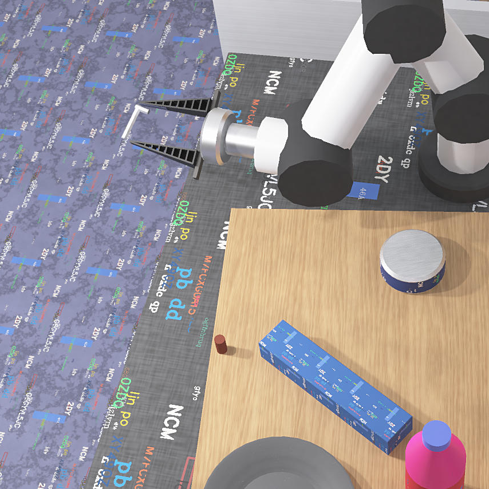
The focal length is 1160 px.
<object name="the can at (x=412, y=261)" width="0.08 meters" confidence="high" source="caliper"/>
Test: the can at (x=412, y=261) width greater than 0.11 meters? no
